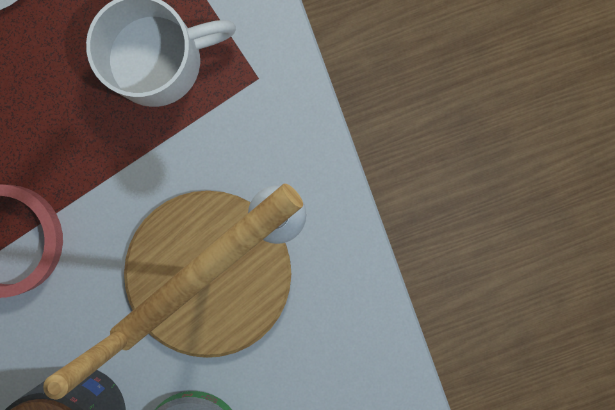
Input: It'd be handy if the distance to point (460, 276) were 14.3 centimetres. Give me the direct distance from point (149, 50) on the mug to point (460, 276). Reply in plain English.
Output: roughly 76.2 centimetres
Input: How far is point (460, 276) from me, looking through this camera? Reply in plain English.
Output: 146.6 centimetres from the camera.
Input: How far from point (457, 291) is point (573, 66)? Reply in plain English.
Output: Straight line: 37.8 centimetres.
